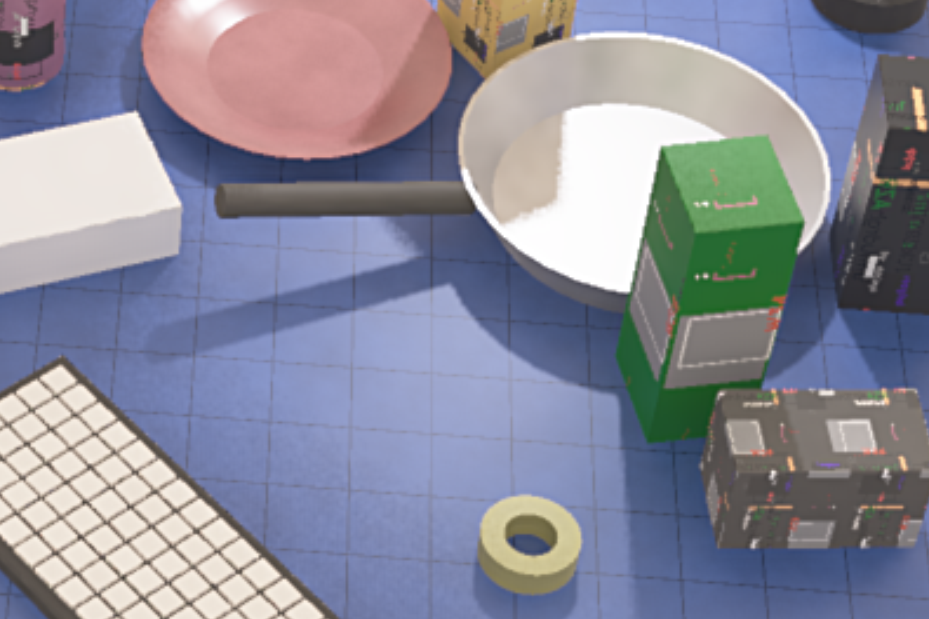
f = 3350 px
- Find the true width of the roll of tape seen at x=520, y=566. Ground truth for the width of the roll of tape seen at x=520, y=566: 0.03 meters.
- 0.03 meters wide.
